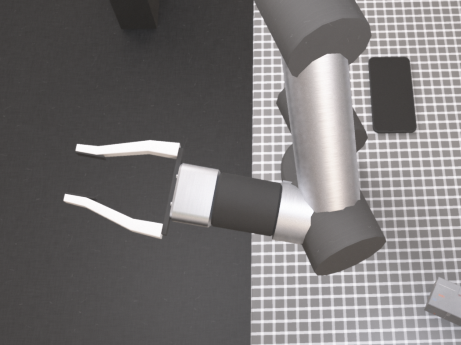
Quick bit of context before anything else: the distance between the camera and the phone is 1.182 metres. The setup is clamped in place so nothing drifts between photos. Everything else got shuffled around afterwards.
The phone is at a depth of 1.182 metres.
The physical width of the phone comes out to 0.078 metres.
